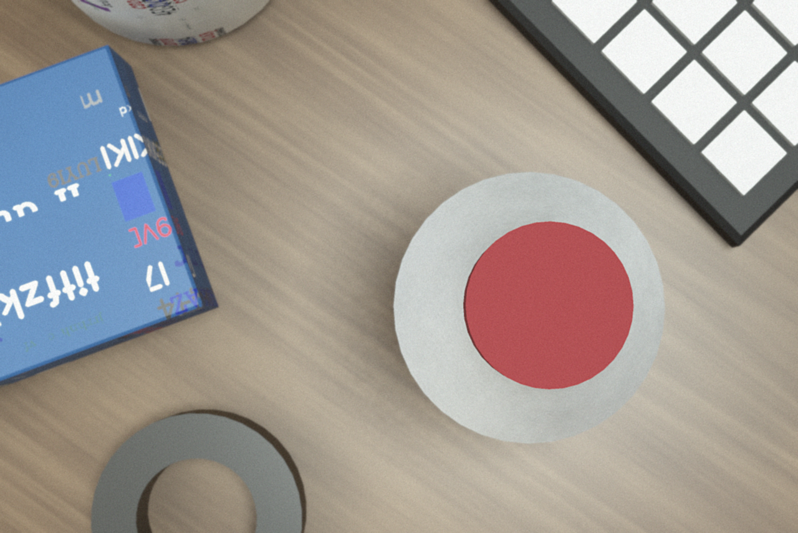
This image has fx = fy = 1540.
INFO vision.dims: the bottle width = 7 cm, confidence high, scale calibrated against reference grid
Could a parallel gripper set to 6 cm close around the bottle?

No

